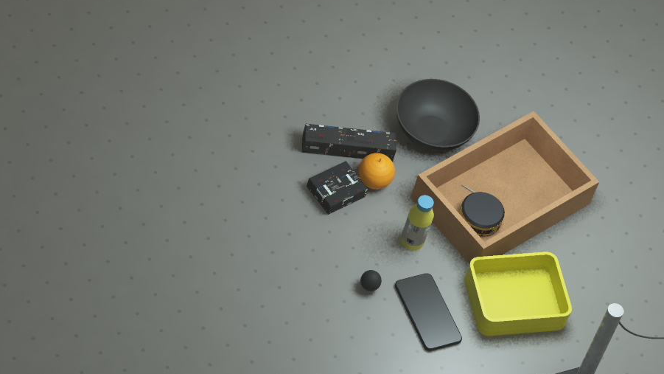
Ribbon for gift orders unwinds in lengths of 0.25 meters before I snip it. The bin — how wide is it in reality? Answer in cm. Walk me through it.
Depth ≈ 502.7 cm
Edges: (469, 297), (566, 289)
Apparent size = sqrt((566 - 469)^2 + (297 - 289)^2) = 97 px
Focal length ≈ 2660 px
True size = depth * apparent size / focal length = 502.7 * 97 / 2660 = 18.3 cm
